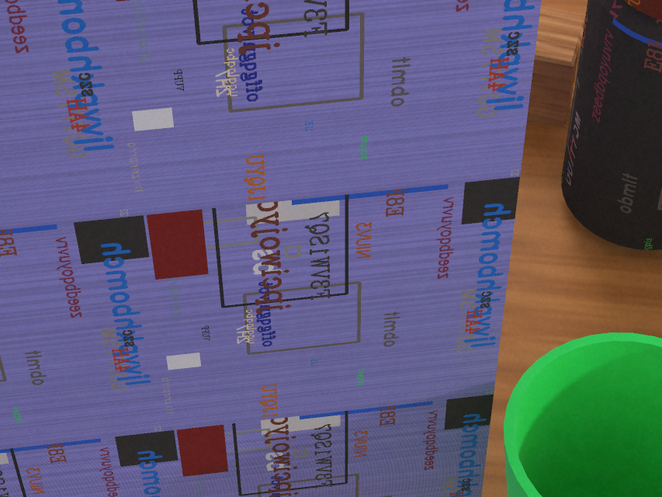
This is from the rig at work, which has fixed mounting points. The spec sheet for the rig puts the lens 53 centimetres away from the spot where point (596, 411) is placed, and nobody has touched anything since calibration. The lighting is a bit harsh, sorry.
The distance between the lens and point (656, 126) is 60 centimetres.
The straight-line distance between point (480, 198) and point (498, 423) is 20 centimetres.
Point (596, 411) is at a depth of 53 centimetres.
